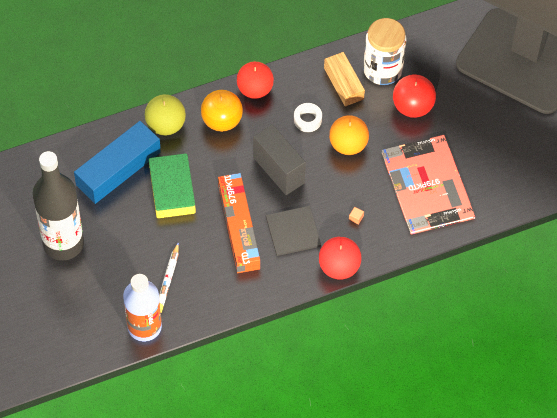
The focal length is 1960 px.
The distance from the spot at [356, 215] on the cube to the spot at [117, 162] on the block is 0.45 m.
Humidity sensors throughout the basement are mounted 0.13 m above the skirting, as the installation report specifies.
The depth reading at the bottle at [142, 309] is 3.4 m.
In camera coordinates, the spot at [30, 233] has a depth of 3.61 m.
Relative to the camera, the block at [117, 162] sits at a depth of 3.62 m.
